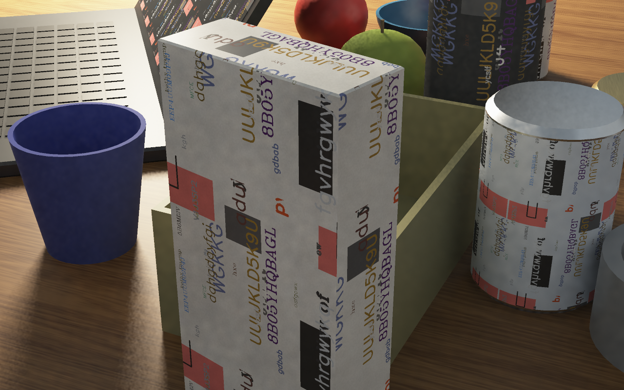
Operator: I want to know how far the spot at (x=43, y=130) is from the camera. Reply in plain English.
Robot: The camera sees the spot at (x=43, y=130) at a depth of 57.5 cm.
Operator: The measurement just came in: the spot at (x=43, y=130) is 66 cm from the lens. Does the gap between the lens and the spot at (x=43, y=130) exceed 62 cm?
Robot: yes
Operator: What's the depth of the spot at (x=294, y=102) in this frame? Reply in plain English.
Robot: Measured from the camera, the spot at (x=294, y=102) is 38.6 cm away.
